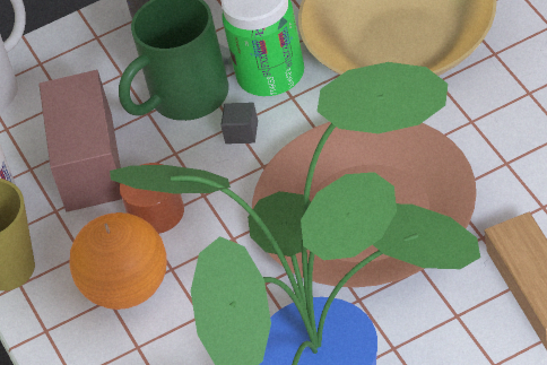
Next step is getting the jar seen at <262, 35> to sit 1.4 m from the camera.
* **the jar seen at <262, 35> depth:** 1.77 m
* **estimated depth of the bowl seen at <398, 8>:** 1.88 m
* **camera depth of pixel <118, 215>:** 1.68 m
